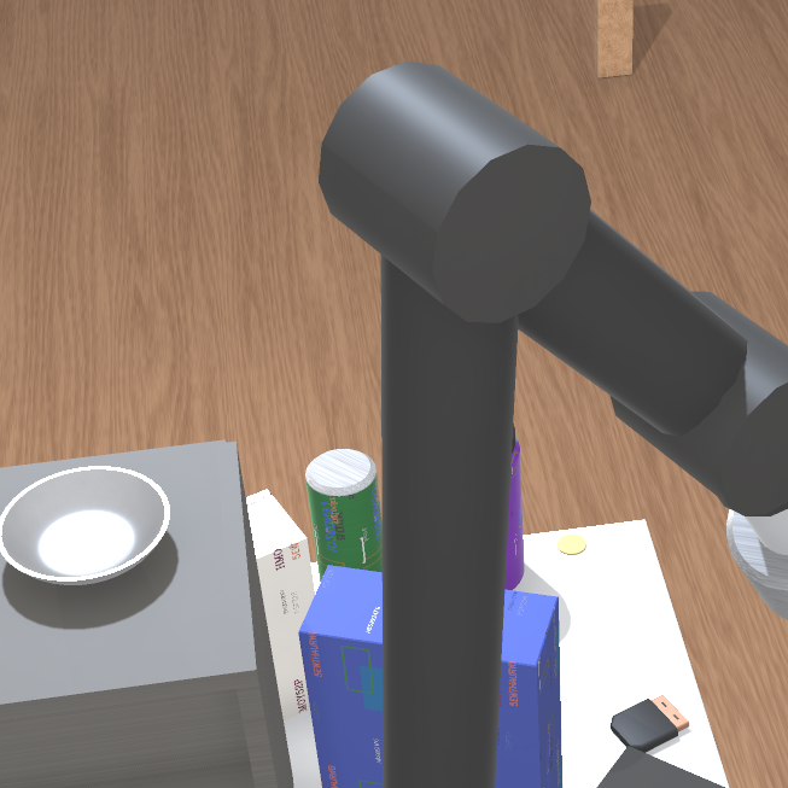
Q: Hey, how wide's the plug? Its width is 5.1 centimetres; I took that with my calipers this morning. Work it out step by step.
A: Physical size ≈ 5.1 cm, as given
So the width is 5.1 cm.
